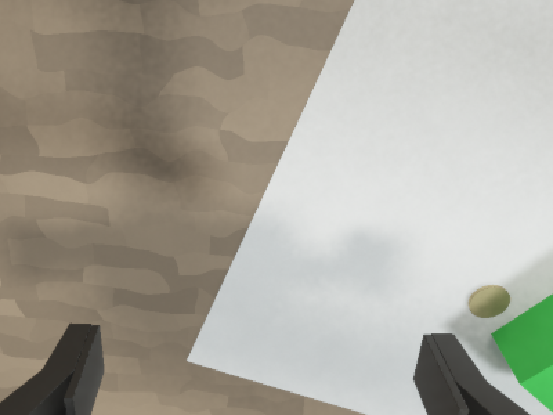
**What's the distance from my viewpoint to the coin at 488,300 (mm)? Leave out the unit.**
269

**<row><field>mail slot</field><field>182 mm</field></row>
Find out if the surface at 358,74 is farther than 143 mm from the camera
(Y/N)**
Y.

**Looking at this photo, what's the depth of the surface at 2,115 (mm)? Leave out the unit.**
216

